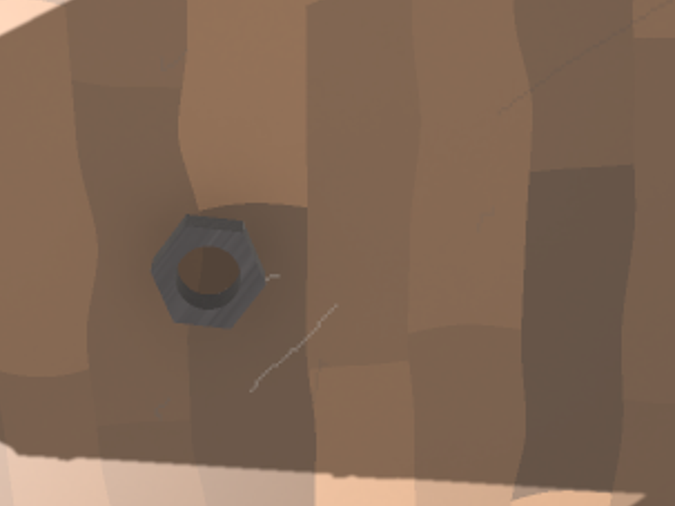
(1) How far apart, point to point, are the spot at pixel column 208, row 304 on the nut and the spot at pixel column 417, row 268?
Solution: 2.8 cm
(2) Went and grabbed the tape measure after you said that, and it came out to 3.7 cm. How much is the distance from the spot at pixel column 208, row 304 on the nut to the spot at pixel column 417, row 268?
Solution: 3.7 cm
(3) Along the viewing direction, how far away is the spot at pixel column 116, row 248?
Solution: 22 cm
